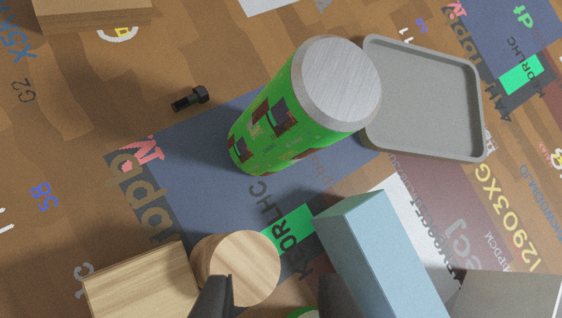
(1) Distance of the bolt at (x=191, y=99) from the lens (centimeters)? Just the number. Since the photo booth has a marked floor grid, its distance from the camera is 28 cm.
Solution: 28
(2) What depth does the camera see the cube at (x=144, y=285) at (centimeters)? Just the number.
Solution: 20
